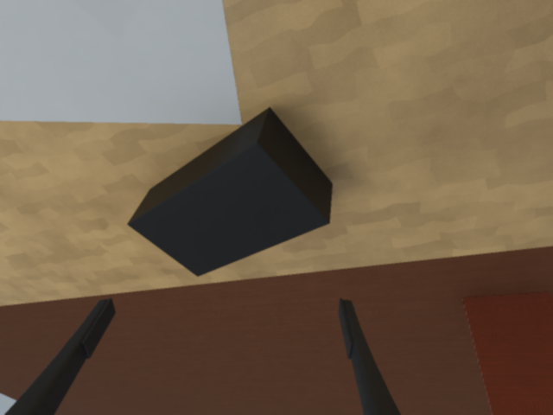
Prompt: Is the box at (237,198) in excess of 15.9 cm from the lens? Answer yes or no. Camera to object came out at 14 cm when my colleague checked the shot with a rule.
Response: no

